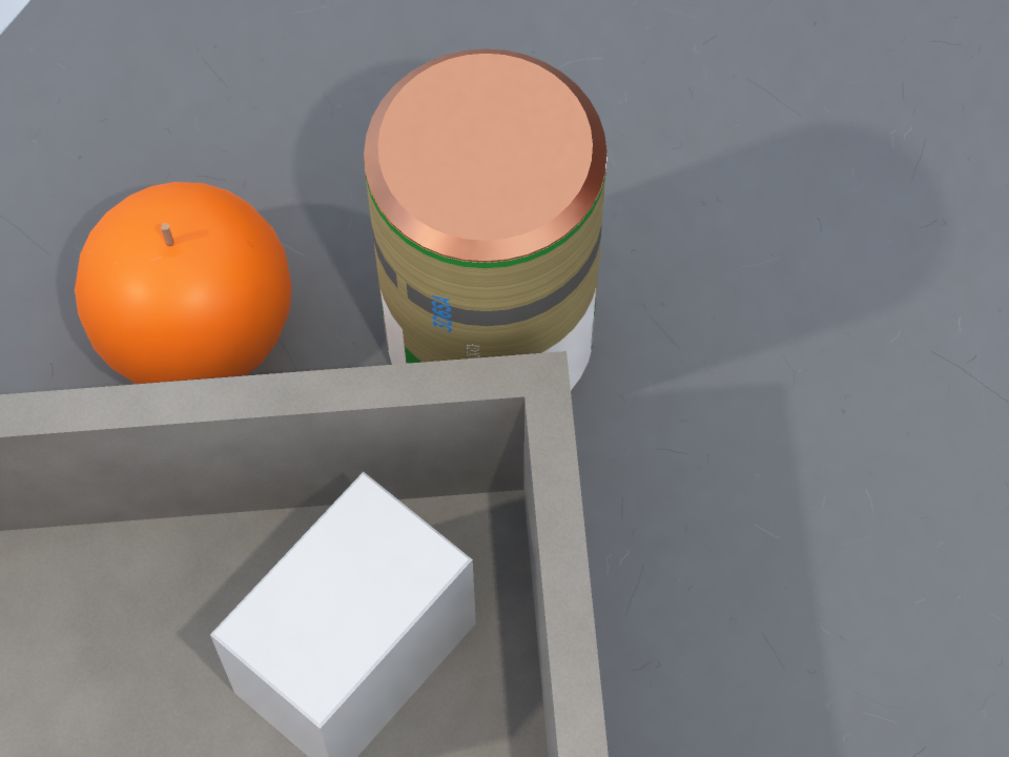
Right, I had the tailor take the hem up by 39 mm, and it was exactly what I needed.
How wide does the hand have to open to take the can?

Approx. 65 mm.

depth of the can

Approx. 584 mm.

